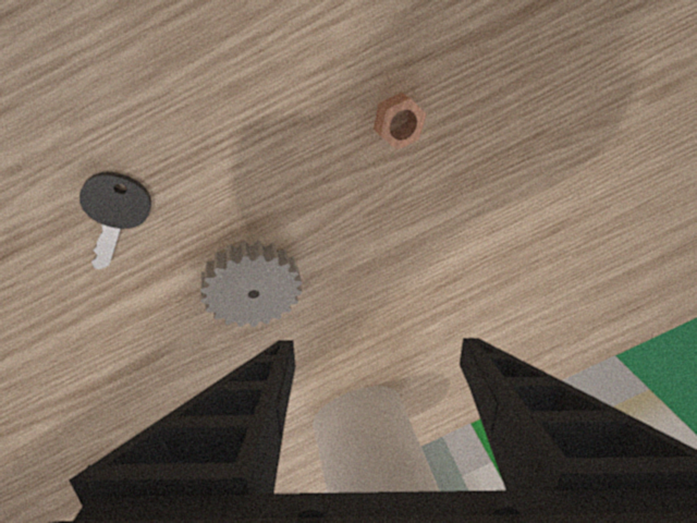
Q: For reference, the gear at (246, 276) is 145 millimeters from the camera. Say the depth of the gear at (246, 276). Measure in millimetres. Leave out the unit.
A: 145
